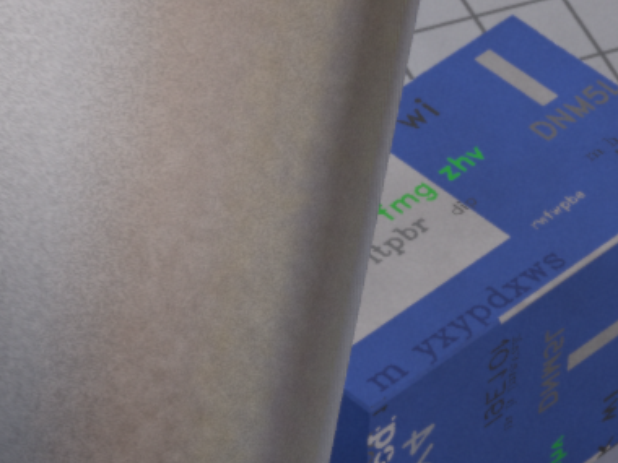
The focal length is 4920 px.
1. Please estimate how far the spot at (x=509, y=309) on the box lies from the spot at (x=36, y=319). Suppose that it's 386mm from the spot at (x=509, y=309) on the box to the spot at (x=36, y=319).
386mm.
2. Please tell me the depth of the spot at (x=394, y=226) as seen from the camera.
1139mm.
